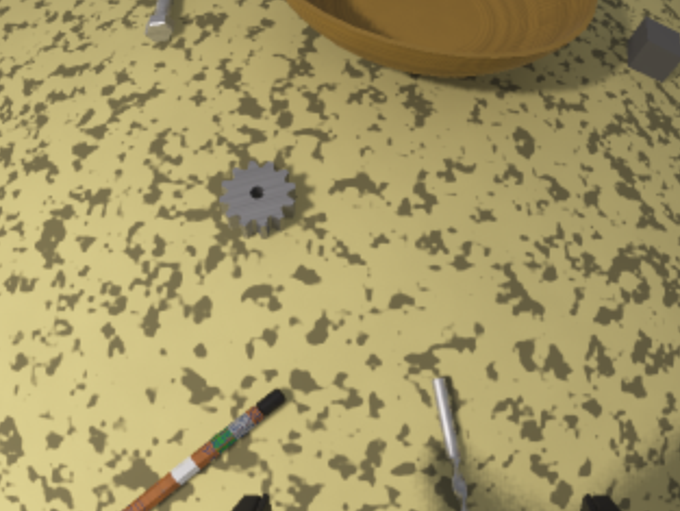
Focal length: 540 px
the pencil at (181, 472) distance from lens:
19.7 cm
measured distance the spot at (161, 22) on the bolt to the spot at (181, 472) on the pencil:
23.6 cm
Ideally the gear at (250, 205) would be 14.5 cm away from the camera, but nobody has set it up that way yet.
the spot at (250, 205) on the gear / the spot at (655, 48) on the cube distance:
27.3 cm
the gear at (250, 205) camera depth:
23.9 cm
